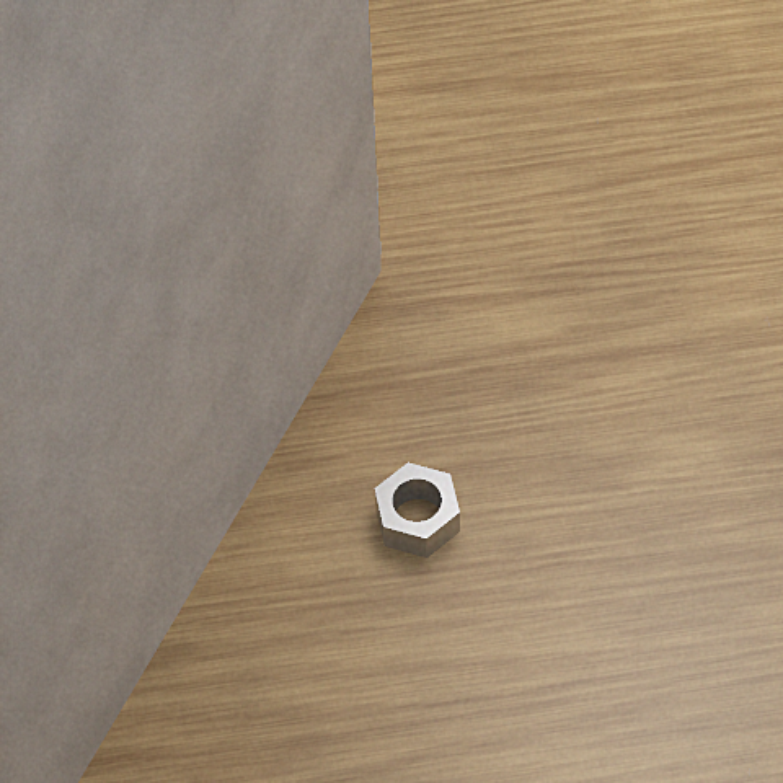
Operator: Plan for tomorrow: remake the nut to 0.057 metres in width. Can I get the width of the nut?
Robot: 0.033 metres
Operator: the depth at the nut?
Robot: 1.192 metres
